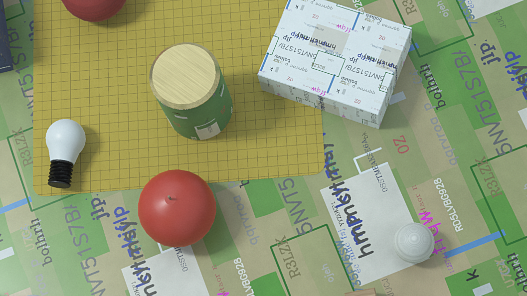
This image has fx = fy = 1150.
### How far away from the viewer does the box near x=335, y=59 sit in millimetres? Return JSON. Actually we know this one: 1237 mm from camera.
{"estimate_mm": 1237}

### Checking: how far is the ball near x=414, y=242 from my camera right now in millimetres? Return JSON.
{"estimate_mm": 1180}

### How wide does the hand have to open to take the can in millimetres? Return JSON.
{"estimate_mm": 71}

